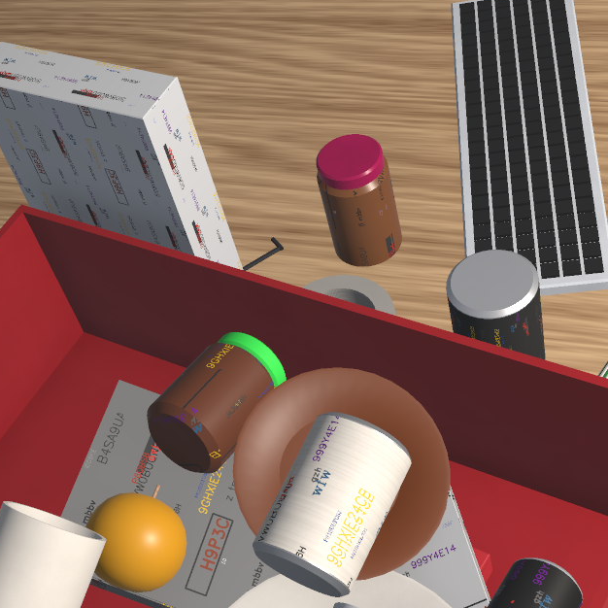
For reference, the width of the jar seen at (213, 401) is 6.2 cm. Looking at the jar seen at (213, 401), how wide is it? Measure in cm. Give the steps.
Actual span ≈ 6.2 cm (as stated)
So the width is 6.2 cm.
